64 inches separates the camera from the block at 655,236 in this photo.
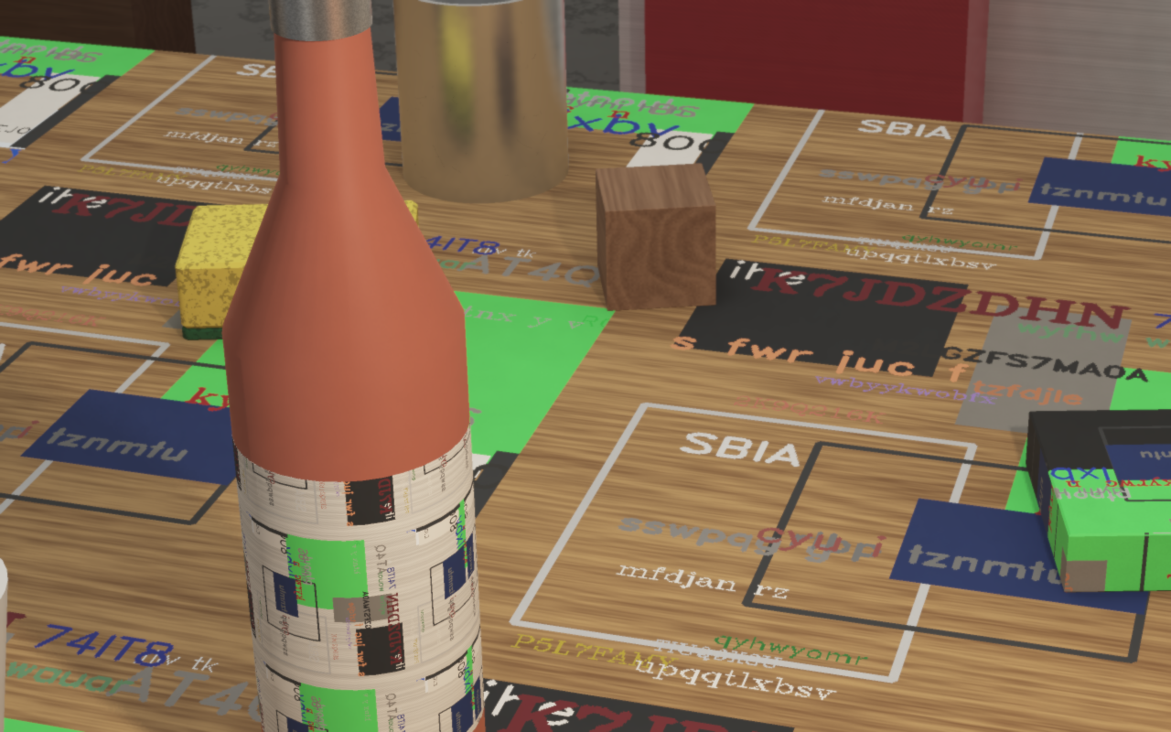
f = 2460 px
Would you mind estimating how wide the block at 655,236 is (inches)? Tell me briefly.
3.1 inches wide.

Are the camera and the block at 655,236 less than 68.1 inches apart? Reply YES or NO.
YES

